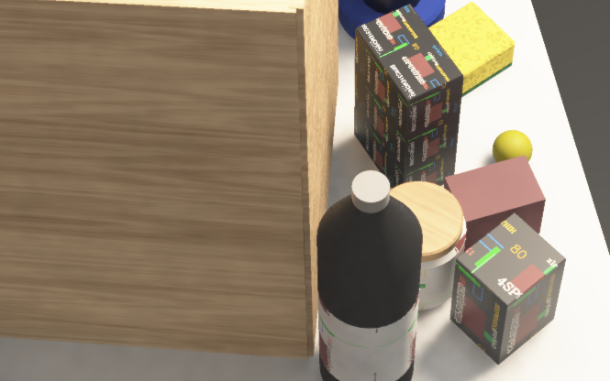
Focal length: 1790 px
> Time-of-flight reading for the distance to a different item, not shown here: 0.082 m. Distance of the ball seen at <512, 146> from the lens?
about 1.77 m
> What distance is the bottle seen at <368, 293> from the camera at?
about 1.48 m
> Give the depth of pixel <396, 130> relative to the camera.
about 1.69 m
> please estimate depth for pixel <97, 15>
about 1.26 m
